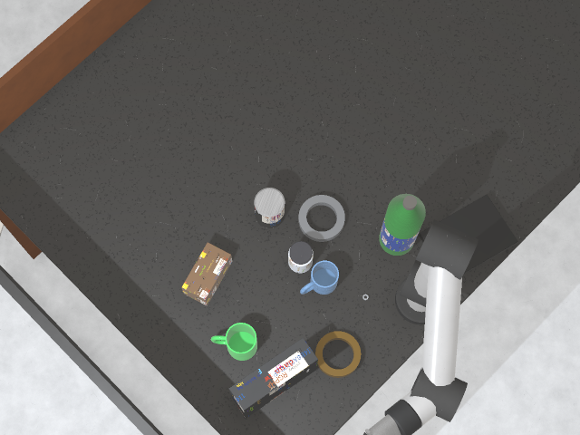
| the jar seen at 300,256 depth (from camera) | 2.74 m |
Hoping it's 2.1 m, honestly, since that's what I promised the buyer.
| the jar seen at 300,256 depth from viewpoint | 2.74 m |
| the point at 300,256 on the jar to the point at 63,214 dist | 0.61 m |
